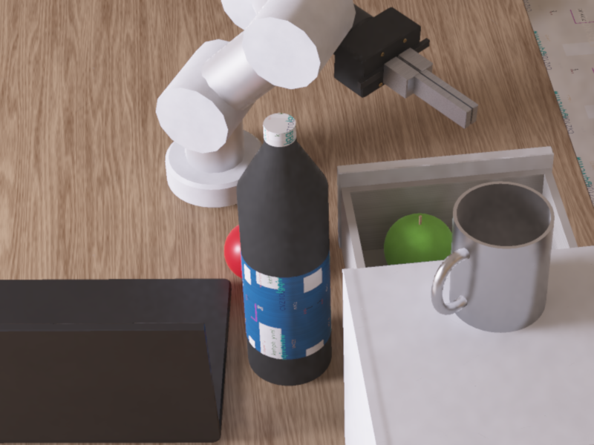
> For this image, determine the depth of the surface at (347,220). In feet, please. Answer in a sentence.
It's 5.2 ft away.
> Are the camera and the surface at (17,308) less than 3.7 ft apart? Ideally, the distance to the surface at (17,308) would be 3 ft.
nope
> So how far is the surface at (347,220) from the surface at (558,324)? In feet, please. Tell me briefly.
Roughly 0.8 ft.
